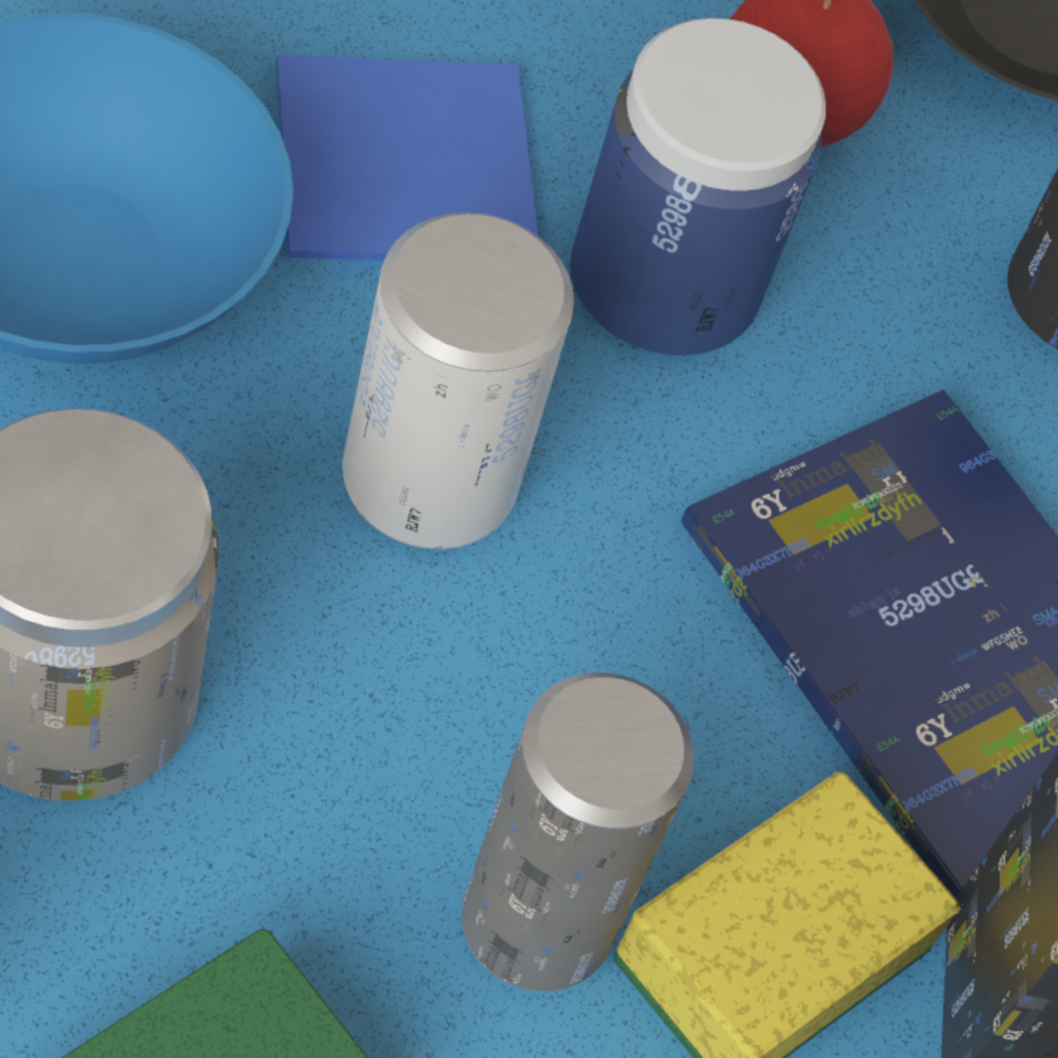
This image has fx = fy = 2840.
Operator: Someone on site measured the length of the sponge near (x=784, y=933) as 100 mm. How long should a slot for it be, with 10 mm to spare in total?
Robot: 110 mm
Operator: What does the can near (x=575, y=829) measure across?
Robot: Approximately 50 mm
